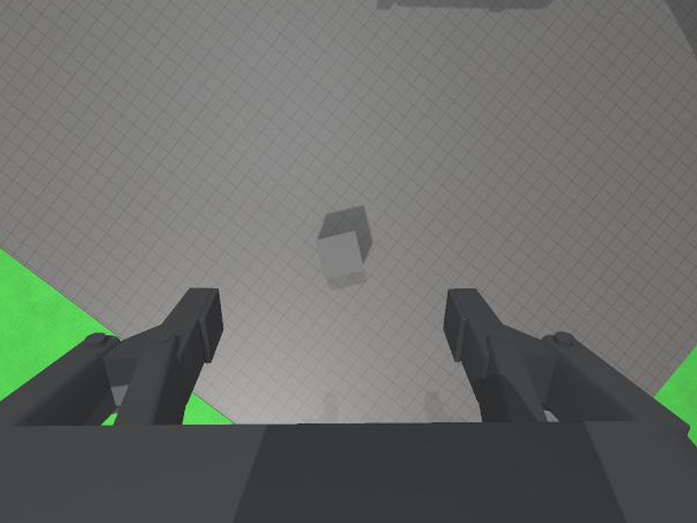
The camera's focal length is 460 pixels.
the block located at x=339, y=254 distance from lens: 39 cm
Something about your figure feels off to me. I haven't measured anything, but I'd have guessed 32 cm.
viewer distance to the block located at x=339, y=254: 39 cm
